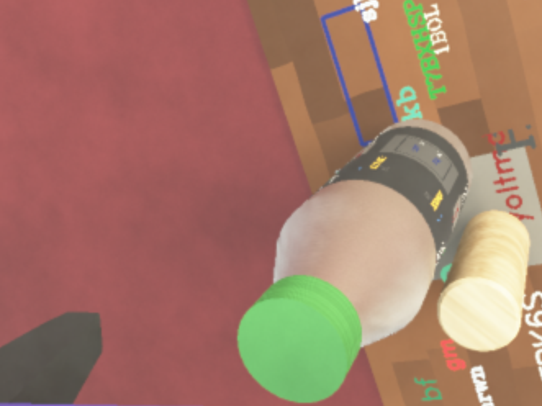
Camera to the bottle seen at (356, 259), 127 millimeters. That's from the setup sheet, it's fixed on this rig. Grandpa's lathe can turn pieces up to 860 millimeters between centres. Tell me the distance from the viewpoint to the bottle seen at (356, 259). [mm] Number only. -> 127
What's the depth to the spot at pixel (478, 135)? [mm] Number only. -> 199
